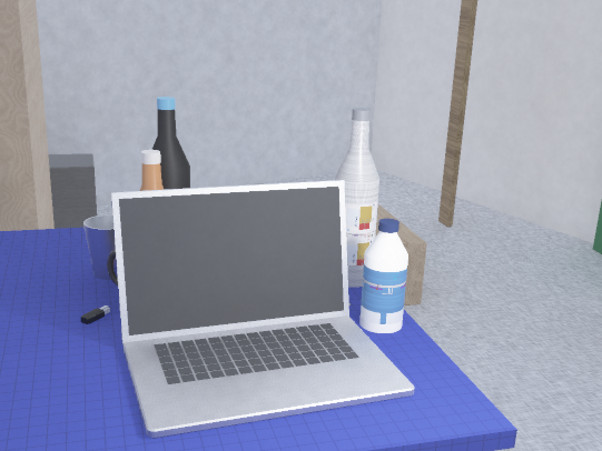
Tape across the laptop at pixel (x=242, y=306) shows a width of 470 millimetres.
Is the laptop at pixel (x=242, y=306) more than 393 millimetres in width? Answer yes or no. Yes.
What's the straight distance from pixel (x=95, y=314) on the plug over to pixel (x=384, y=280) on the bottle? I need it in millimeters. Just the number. 598
